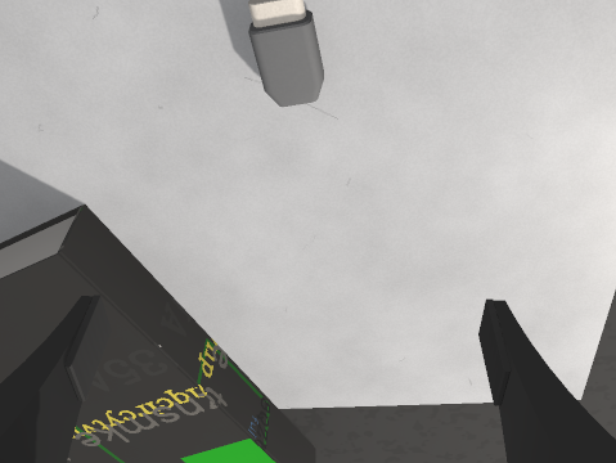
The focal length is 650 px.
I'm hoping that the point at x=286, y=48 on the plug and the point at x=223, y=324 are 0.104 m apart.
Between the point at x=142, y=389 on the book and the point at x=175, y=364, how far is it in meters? It's about 0.021 m.
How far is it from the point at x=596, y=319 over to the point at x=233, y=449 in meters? 0.166 m or so.
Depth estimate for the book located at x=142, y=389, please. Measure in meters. 0.259 m from the camera.
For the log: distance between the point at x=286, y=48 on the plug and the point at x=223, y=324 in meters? 0.131 m
